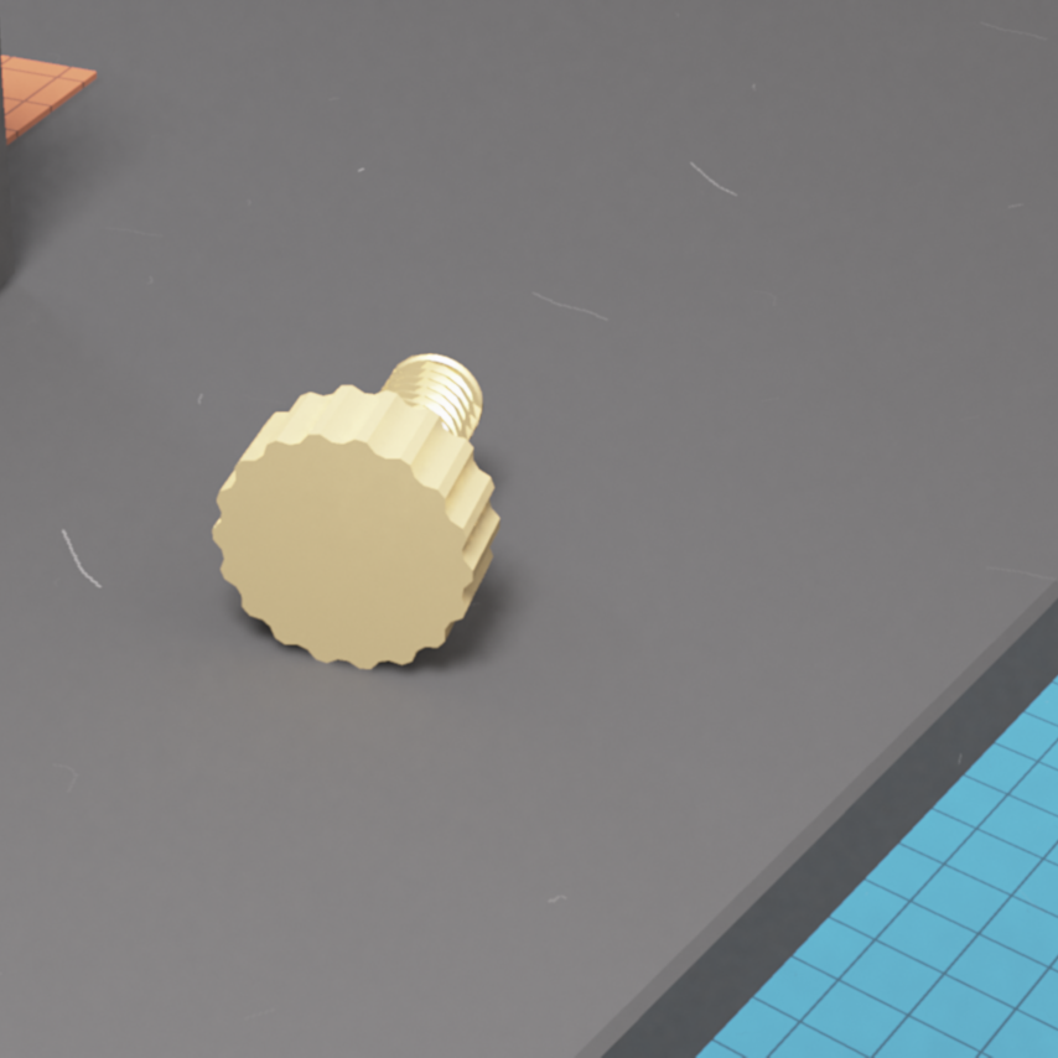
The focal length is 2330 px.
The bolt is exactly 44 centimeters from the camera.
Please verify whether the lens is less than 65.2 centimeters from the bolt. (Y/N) Y.
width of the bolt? 5.4 centimeters.
